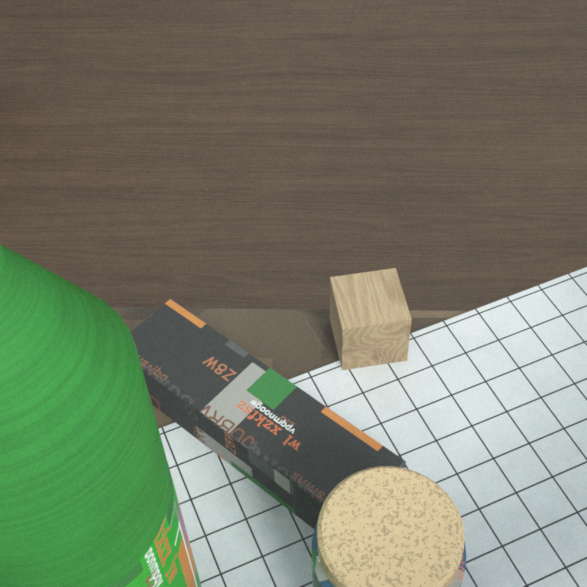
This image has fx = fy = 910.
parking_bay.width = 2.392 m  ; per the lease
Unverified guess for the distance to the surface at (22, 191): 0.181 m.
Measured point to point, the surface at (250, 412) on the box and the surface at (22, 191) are 1.574 m apart.
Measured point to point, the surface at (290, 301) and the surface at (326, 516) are 1.339 m apart.
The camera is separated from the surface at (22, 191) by 1.958 m.
